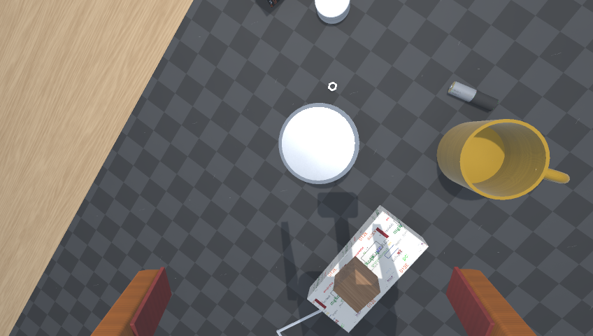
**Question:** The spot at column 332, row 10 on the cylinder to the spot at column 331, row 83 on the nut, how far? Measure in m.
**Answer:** 0.08 metres

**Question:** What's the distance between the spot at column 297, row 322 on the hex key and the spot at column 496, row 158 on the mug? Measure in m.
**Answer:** 0.325 metres

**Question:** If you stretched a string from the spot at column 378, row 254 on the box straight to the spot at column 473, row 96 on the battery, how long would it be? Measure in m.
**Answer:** 0.206 metres

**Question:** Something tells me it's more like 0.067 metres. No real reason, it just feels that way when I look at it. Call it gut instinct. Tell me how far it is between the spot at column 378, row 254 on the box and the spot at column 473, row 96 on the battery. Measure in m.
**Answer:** 0.206 metres

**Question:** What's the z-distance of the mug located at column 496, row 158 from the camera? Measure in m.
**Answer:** 0.34 metres

